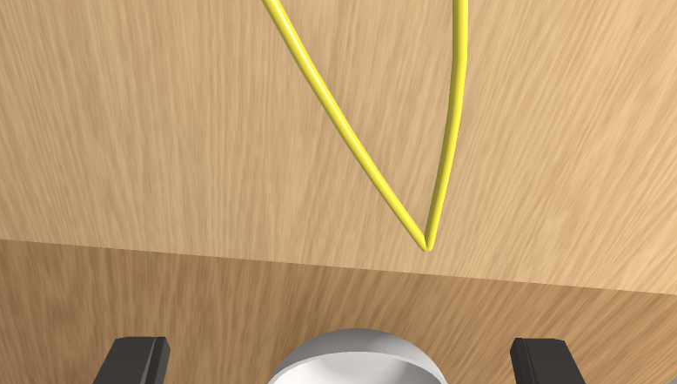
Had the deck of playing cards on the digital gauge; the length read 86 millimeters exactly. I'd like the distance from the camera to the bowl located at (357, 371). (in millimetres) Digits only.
381

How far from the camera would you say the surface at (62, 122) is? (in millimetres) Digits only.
249

